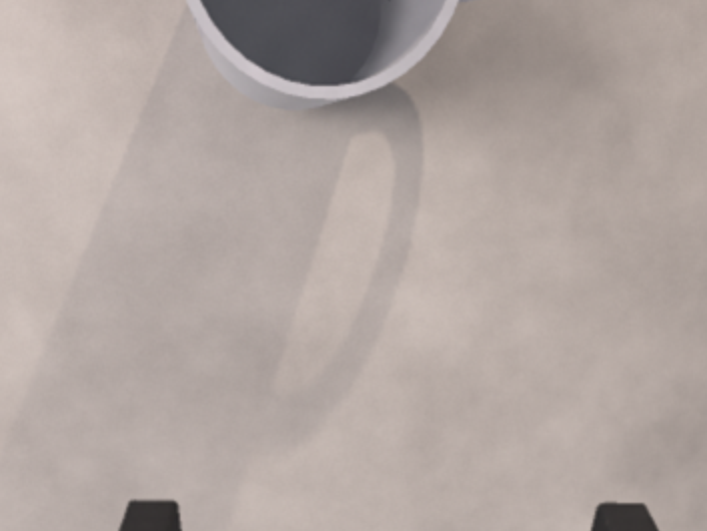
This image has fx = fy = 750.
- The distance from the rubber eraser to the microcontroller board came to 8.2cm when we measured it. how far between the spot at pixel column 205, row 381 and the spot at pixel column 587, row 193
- ~18.3cm
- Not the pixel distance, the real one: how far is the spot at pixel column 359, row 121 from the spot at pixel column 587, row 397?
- ~16.4cm
